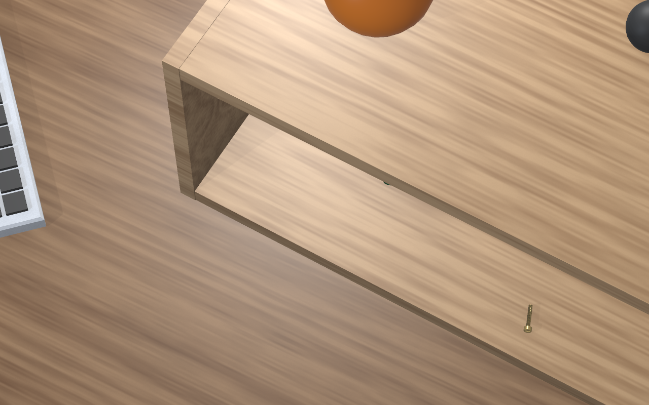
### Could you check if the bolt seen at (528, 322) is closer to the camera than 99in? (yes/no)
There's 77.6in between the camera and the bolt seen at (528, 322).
Yes.

